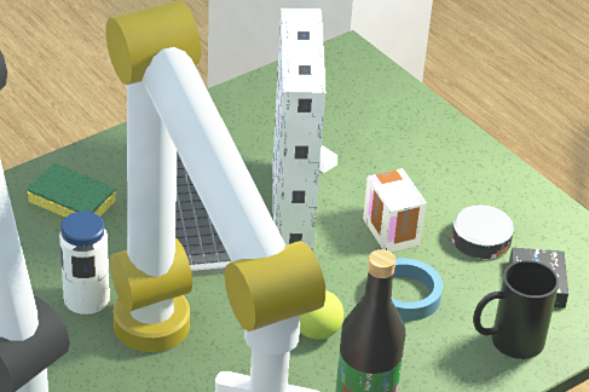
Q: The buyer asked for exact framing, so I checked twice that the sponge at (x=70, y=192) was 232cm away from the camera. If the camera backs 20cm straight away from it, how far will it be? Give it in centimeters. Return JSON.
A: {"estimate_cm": 252}
